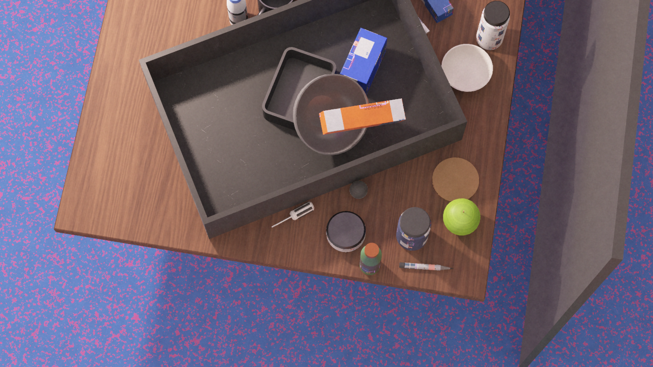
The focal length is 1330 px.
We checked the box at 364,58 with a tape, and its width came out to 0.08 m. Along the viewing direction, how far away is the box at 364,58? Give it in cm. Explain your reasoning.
Real size ~ 8.0 cm, as given
Opposite edges: (349, 54), (378, 67)
Apparent size = sqrt((378 - 349)**2 + (67 - 54)**2) = 32 px
Distance = focal length * real size / apparent size = 1330 * 8.0 / 32 = 332.5 cm
